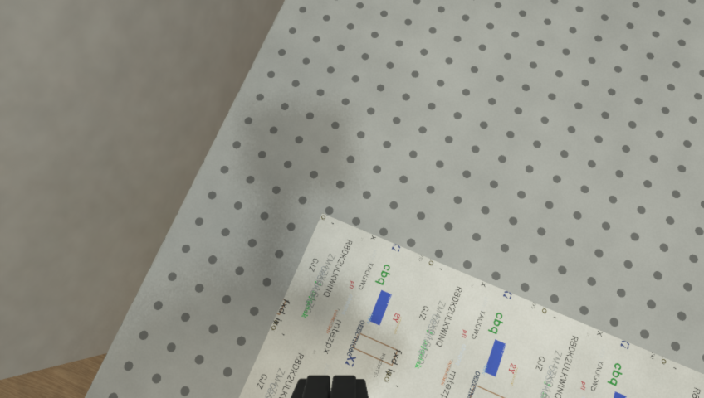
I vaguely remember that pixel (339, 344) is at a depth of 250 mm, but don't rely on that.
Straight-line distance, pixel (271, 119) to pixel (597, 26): 197 mm.
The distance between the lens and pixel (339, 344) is 197 mm.
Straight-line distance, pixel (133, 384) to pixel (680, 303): 270 mm.
